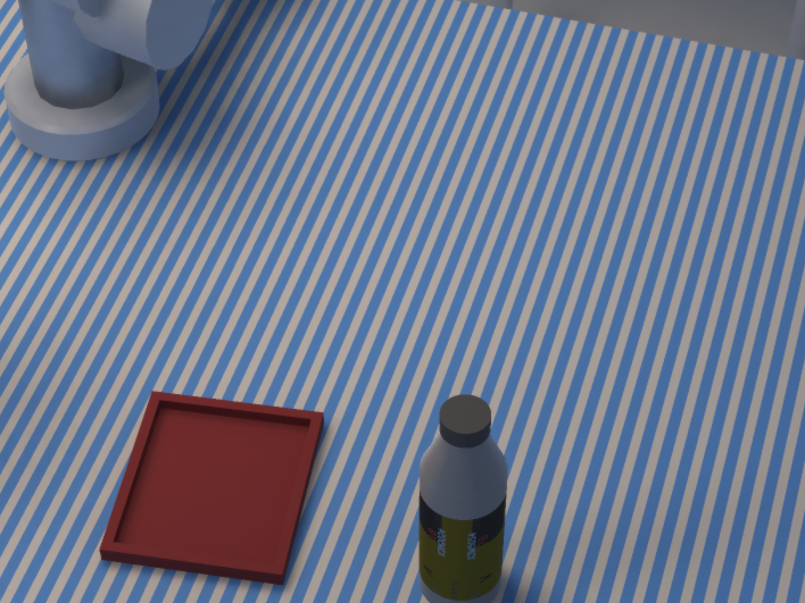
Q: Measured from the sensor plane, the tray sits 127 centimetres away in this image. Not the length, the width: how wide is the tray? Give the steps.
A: Depth = 127.0 cm (from the question)
Edge pixels: (124, 473), (303, 499)
Size in pixels = √((303 − 124)² + (499 − 473)²) = 181 px
Focal length ≈ 1910 px
Real size = depth × size in pixels ÷ focal length = 127.0 × 181 ÷ 1910 = 12.0 cm
